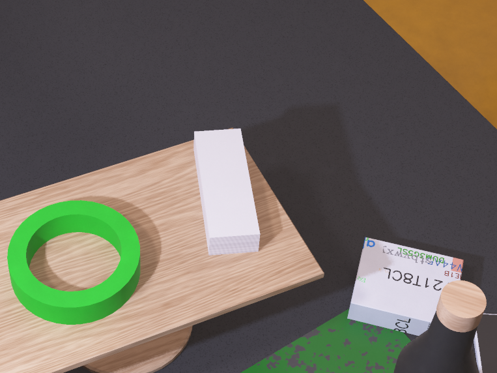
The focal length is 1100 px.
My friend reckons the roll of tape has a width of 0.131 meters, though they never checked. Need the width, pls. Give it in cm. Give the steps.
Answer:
Distance from the camera ≈ 86.8 cm
Edge pixels: (8, 262), (140, 262)
Apparent size = 140 − 8 = 132 px
Physical size = distance from the camera × apparent size ÷ focal length = 86.8 × 132 ÷ 1100 = 10.4 cm
